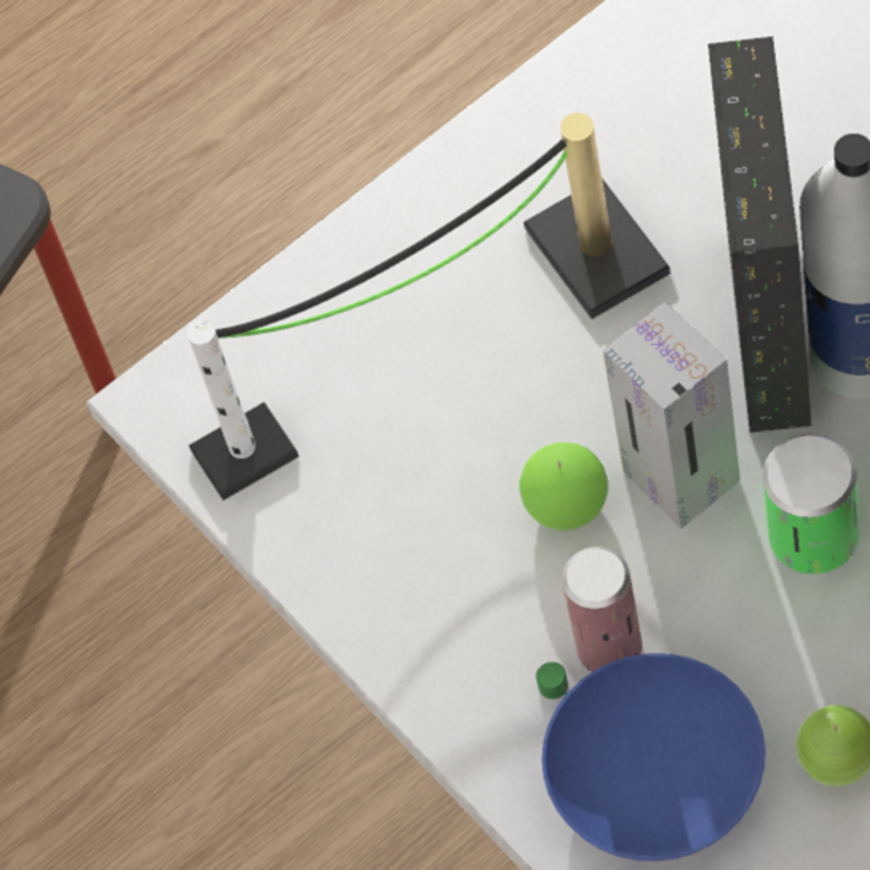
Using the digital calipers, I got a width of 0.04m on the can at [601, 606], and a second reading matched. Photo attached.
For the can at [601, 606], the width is 0.04m.
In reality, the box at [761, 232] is 0.04m wide.
